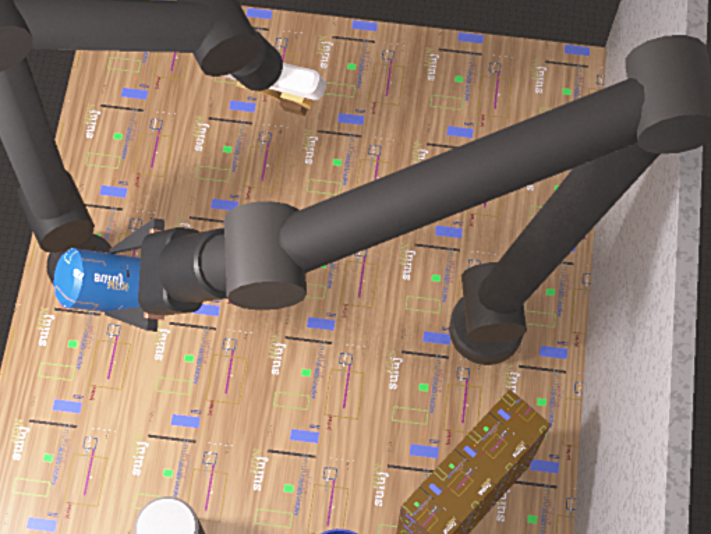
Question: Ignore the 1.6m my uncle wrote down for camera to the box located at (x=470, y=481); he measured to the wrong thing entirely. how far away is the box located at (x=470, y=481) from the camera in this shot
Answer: 1.477m from the camera.

